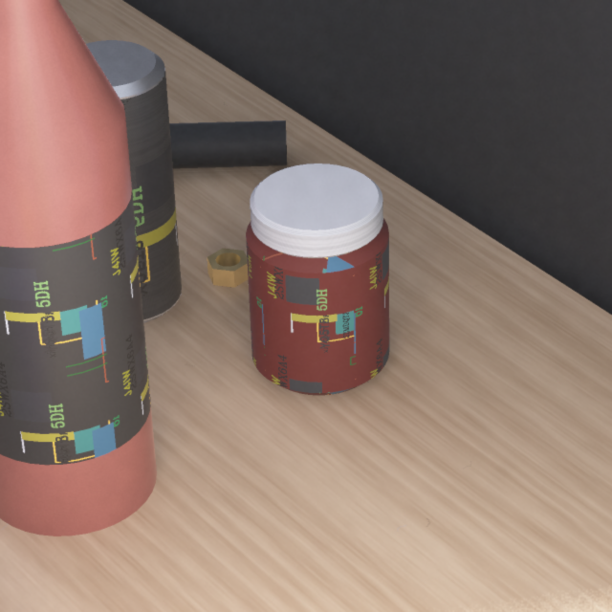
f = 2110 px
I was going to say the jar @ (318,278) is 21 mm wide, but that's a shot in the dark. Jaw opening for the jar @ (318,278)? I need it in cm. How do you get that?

Depth ≈ 97.1 cm
Edges: (248, 279), (388, 279)
Apparent size = 388 − 248 = 140 px
Physical size = depth × apparent size ÷ focal length = 97.1 × 140 ÷ 2110 = 6.4 cm
